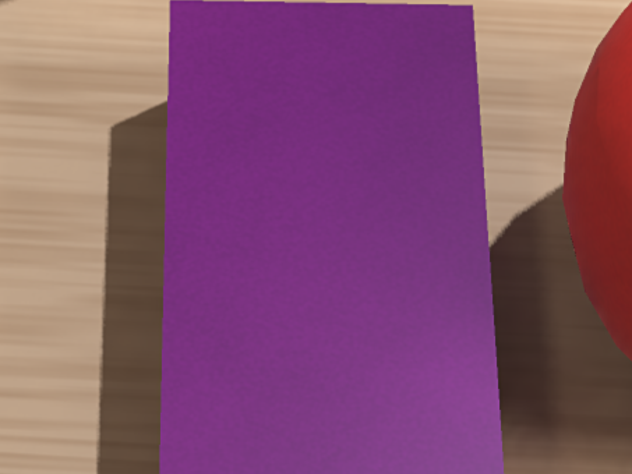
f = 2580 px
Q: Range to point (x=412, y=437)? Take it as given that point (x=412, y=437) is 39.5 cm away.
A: 39.5 cm
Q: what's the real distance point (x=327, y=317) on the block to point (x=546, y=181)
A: 6.8 cm
